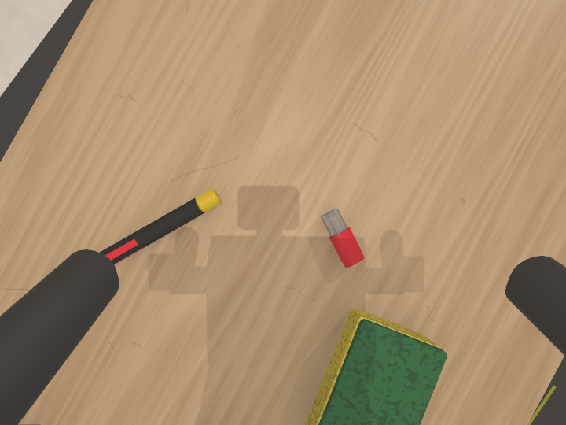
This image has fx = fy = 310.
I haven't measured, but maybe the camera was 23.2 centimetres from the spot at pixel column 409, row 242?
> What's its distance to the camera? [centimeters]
21.5
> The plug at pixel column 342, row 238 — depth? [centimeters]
20.1
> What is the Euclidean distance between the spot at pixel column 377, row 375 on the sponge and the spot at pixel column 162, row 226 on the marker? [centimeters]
16.1
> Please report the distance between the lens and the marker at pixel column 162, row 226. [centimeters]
19.5
